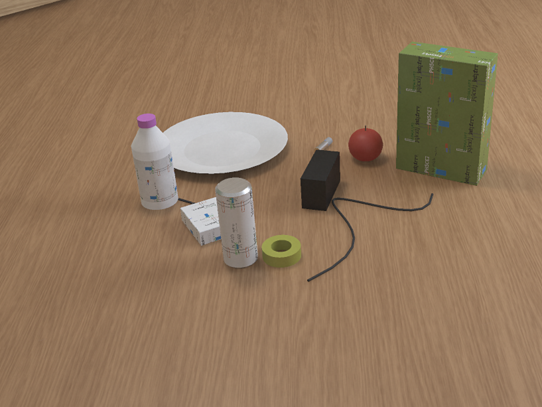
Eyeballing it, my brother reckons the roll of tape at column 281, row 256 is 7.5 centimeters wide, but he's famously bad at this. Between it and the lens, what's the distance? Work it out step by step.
Real span ≈ 5.9 cm
Opposite edges: (262, 251), (300, 251)
Span in pixels = 300 − 262 = 38 px
Focal length ≈ 760 px
Depth = focal length × real span / span in pixels = 760 × 5.9 / 38 = 118.0 cm
